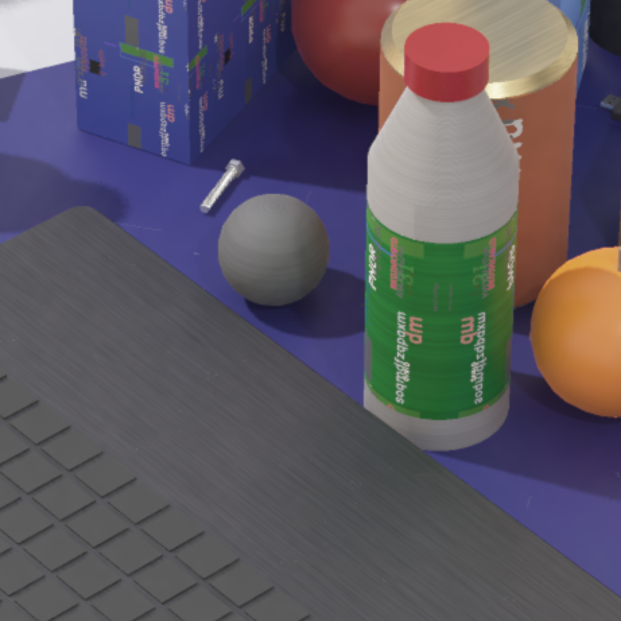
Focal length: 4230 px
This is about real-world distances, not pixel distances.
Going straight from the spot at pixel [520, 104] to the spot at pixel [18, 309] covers 21 cm.
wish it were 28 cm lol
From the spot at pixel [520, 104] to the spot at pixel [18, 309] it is 21 cm.
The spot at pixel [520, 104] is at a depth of 156 cm.
